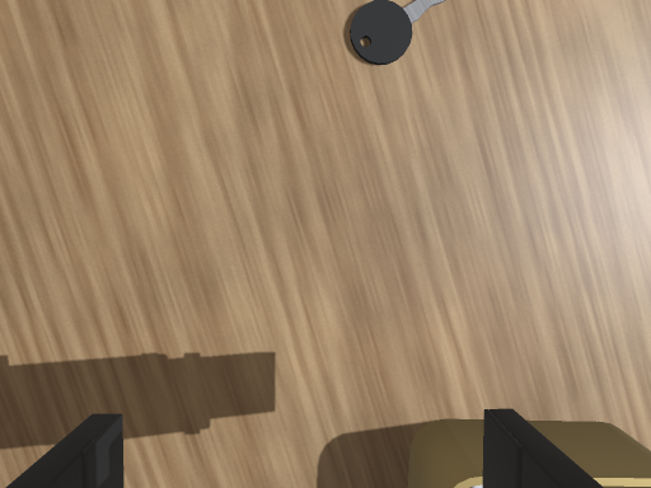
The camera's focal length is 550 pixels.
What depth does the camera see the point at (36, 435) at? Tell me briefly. Roughly 21.1 cm from the viewpoint.
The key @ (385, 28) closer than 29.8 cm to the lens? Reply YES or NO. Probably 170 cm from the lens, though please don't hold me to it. YES
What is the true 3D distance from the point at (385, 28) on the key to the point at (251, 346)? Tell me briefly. About 12.9 cm.
